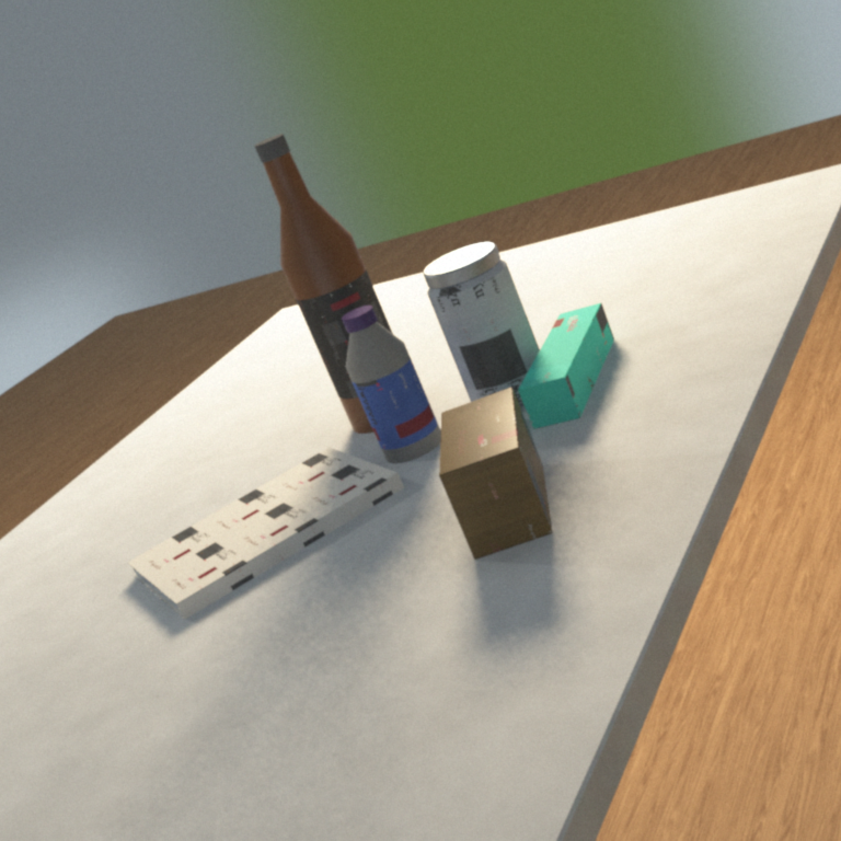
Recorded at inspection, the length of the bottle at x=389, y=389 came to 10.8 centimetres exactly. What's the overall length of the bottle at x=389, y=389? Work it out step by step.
Actual size = 10.8 cm (given)
So the length is 10.8 cm.
